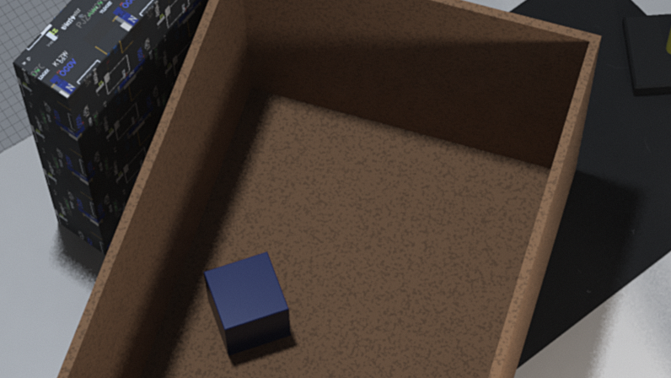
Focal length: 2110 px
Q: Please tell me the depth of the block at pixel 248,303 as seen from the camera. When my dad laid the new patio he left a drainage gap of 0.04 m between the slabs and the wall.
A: Maybe 1.7 m.
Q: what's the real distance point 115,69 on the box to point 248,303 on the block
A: Looks like 0.23 m.
